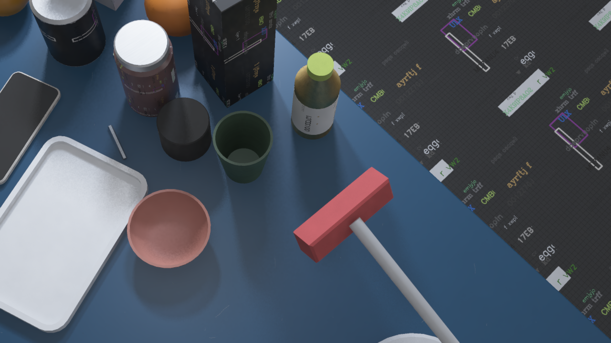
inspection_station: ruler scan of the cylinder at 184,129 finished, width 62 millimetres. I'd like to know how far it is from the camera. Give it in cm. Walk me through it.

Real size ~ 6.2 cm (as stated)
Opposite edges: (158, 132), (210, 126)
Size in pixels = sqrt((210 - 158)**2 + (132 - 126)**2) = 52 px
Focal length ~ 850 px
Distance from the camera = focal length * real size / size in pixels = 850 * 6.2 / 52 = 101.3 cm
